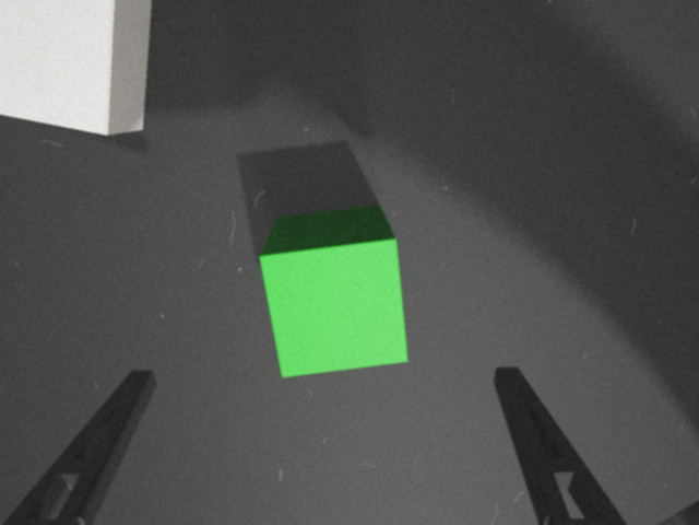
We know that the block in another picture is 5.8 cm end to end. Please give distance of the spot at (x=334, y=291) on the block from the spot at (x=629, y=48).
16.1 cm.
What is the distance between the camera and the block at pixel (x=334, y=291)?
17.1 cm.
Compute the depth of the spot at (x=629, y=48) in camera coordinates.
20.5 cm.
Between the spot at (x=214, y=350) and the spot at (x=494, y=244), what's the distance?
14.4 cm.
